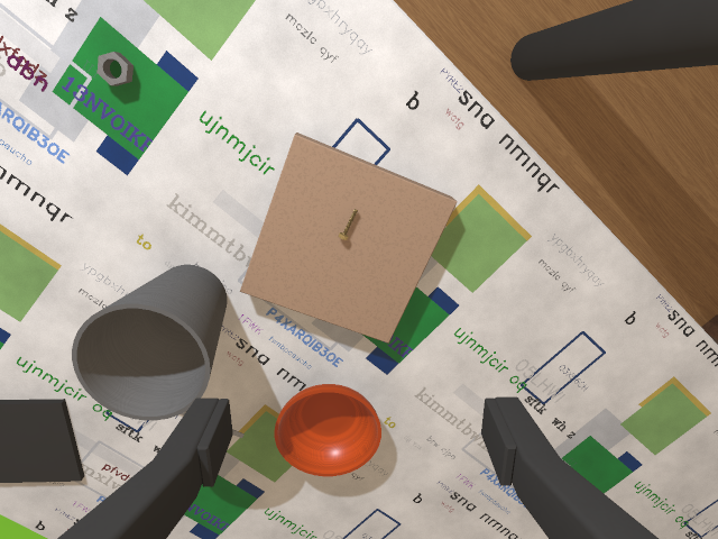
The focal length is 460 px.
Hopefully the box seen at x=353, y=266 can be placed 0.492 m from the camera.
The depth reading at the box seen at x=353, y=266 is 0.363 m.
